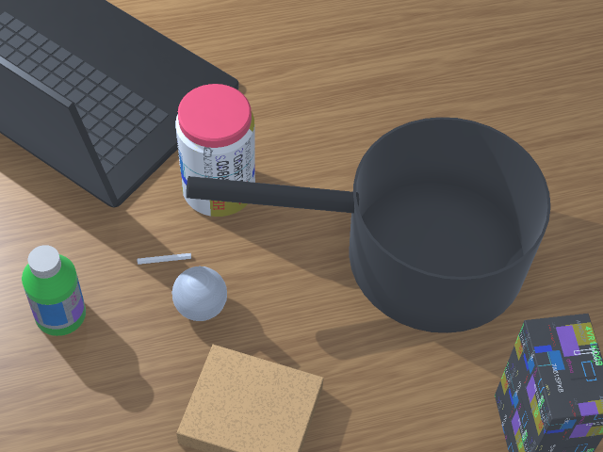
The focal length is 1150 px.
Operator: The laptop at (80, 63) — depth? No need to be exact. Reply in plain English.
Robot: The laptop at (80, 63) has a depth from the camera of 138 centimetres.
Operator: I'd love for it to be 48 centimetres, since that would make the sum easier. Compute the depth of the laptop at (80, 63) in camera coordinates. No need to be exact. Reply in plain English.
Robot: Relative to the camera, the laptop at (80, 63) sits at a depth of 138 centimetres.
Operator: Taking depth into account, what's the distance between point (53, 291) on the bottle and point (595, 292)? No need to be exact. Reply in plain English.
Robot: Going straight from point (53, 291) on the bottle to point (595, 292) covers 57 centimetres.
